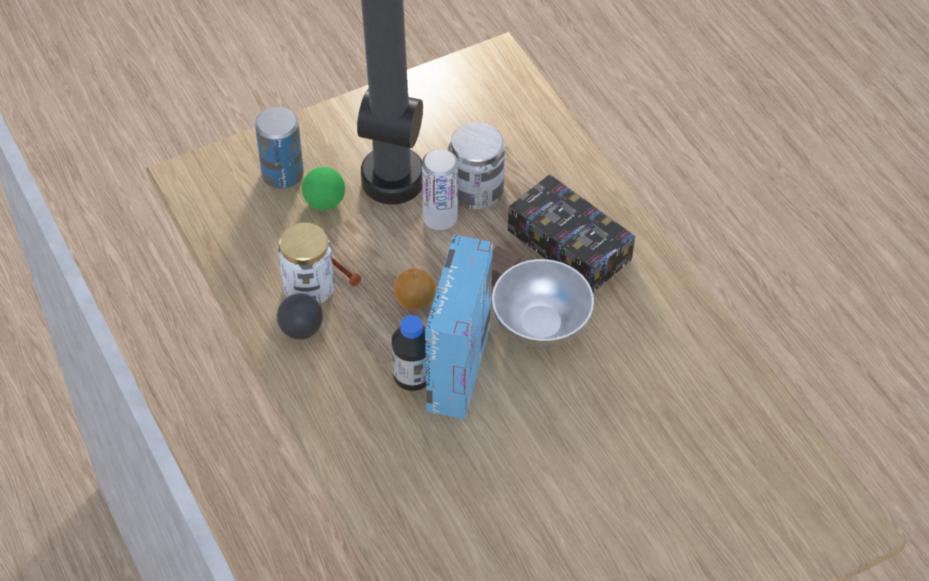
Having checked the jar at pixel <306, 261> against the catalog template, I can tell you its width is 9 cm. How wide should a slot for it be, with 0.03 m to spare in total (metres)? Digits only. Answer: 0.12
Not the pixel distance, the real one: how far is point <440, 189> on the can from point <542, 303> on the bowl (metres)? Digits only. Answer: 0.28
